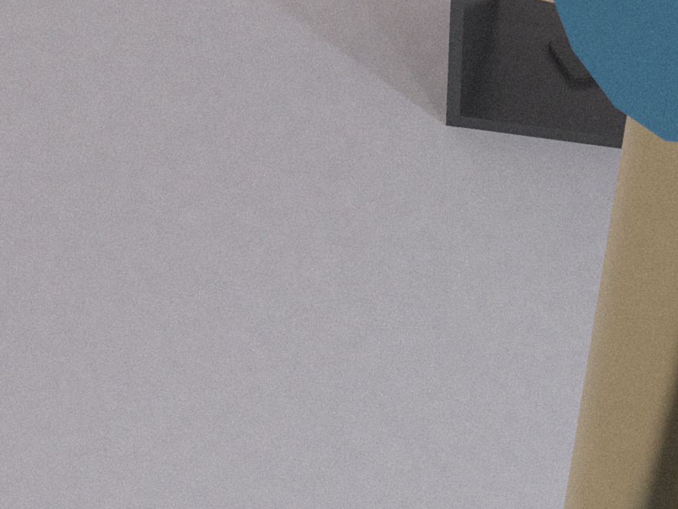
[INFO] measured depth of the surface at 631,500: 90.9 cm
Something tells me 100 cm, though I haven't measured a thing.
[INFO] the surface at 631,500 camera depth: 90.9 cm
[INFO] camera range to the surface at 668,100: 79.2 cm
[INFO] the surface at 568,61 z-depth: 294.4 cm
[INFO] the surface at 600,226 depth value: 275.8 cm
